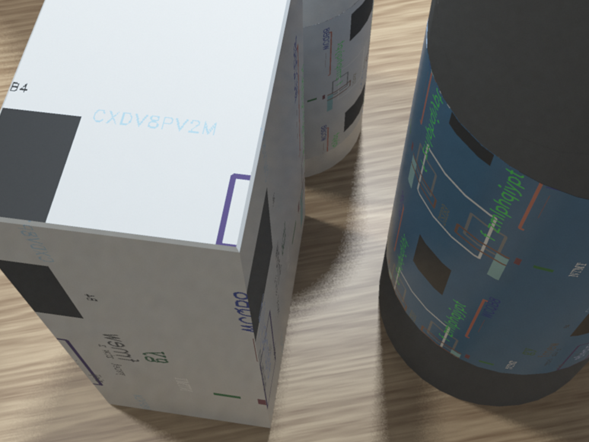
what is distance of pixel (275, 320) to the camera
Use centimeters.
Pixel (275, 320) is at a depth of 26.8 cm.
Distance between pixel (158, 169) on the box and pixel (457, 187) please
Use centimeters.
The direct distance between pixel (158, 169) on the box and pixel (457, 187) works out to 7.4 cm.
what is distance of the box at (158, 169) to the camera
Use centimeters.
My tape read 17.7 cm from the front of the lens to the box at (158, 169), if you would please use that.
The depth of the box at (158, 169) is 17.7 cm.
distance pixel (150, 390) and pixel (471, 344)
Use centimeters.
The Euclidean distance from pixel (150, 390) to pixel (471, 344) measures 11.2 cm.
